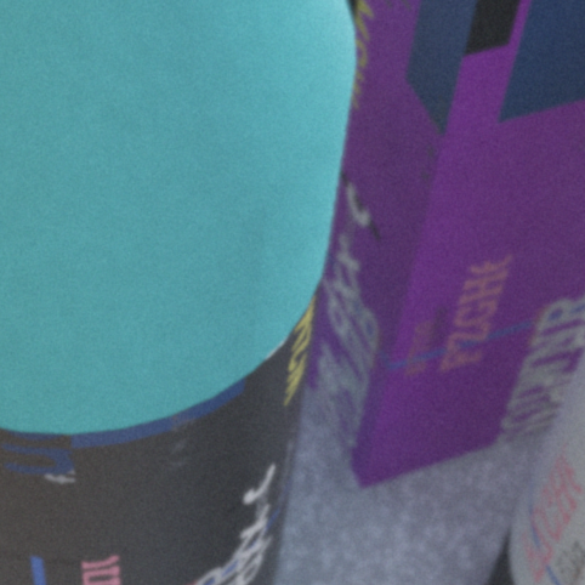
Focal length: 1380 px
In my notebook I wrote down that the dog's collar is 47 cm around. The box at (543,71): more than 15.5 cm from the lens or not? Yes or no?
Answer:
yes
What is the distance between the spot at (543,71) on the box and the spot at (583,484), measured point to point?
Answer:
7.3 cm
